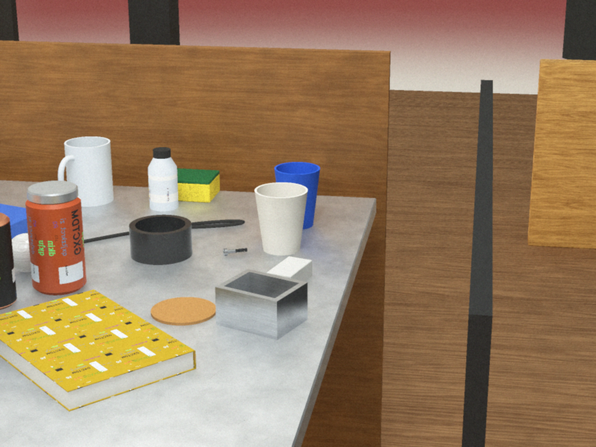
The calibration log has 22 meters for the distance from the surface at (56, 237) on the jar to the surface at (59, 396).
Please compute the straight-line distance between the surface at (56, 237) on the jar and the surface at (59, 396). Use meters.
Roughly 0.33 meters. The 22 meters figure must have the wrong number or unit.
